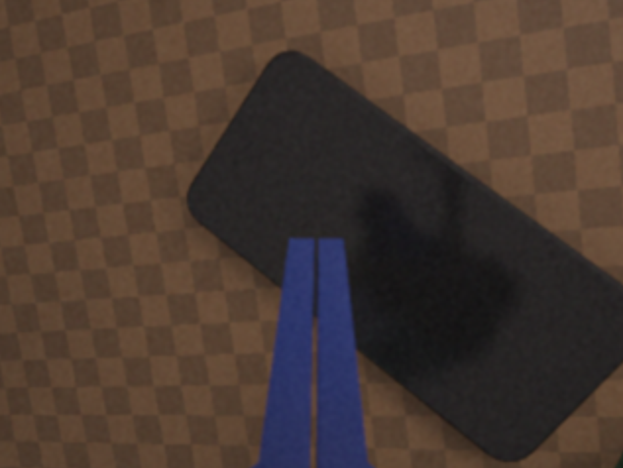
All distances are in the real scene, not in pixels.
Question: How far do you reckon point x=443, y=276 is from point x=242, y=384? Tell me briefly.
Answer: approx 8.9 centimeters

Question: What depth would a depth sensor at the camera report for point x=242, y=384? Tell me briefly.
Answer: I'd estimate 19.2 centimeters.

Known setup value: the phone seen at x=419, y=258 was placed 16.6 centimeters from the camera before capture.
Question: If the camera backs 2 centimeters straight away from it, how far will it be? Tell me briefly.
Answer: That would be 18.6 centimeters.

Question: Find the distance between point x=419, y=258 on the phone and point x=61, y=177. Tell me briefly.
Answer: I get 15.3 centimeters.

